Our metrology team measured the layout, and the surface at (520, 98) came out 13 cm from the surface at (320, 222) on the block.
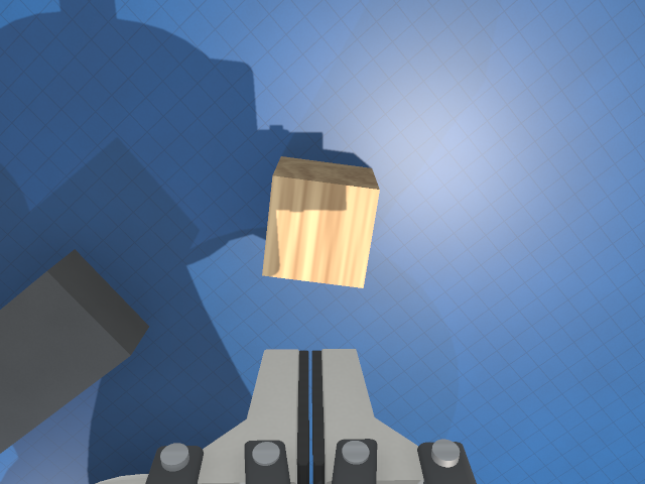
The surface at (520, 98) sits 31 cm from the camera.
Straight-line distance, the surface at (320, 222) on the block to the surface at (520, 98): 13 cm.
